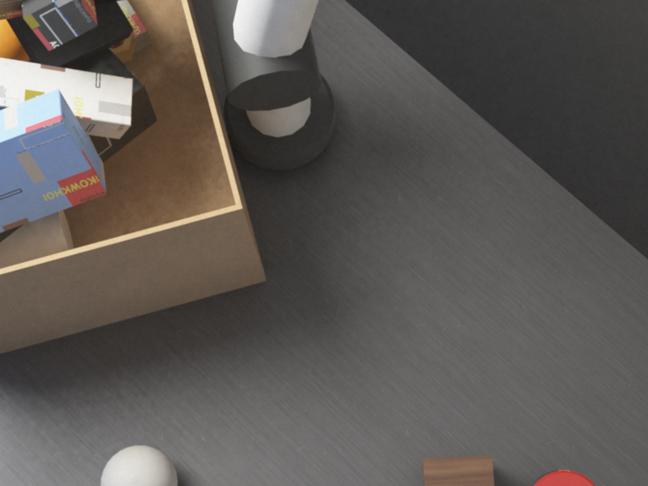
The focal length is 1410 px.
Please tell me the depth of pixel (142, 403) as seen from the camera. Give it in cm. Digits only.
128.3

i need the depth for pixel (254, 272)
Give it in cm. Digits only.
127.6

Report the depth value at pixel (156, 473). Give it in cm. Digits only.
120.5

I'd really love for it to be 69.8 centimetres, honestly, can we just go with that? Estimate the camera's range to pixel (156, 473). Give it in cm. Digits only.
120.5

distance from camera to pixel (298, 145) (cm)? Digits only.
131

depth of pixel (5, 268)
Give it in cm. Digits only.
109.5

